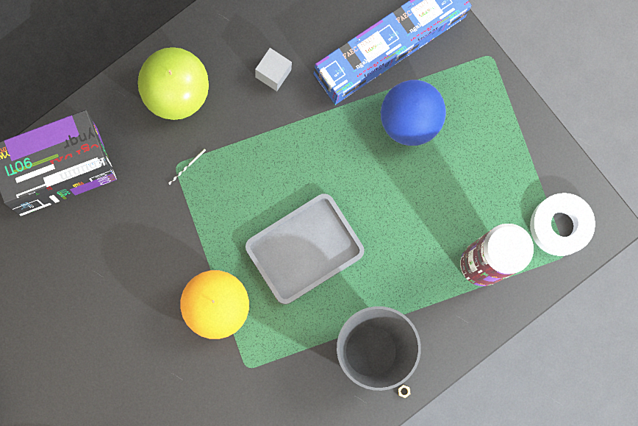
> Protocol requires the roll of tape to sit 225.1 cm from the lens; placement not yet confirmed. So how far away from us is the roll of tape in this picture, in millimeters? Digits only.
1213
